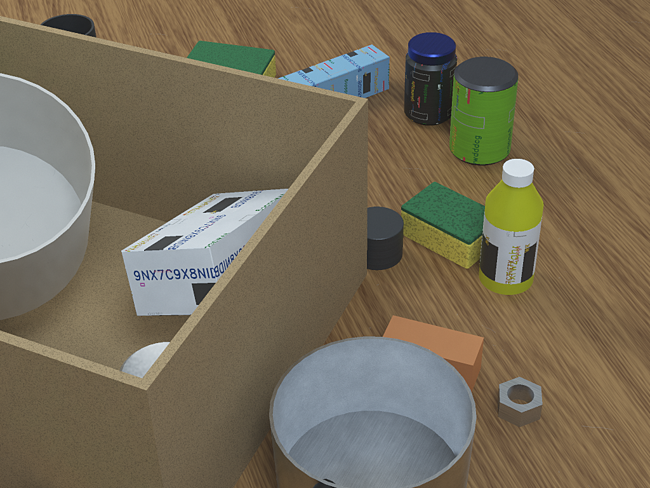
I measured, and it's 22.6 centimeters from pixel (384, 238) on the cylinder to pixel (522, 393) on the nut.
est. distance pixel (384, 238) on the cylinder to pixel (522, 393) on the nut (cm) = 22.6
